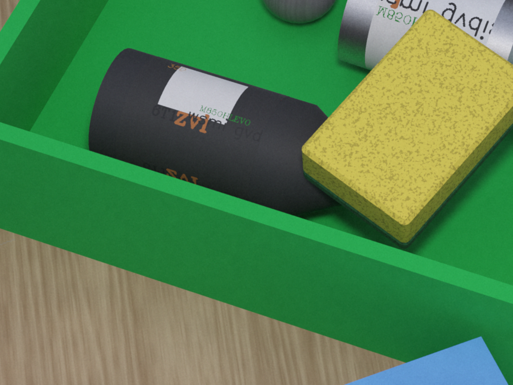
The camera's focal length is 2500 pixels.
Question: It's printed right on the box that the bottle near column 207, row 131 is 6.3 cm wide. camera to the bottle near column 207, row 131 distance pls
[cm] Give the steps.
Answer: Actual size ~ 6.3 cm, as given
Opposite edges: (207, 187), (240, 81)
Apparent size = sqrt((240 - 207)**2 + (187 - 81)**2) = 111 px
Distance = focal length * actual size / apparent size = 2500 * 6.3 / 111 = 141.9 cm
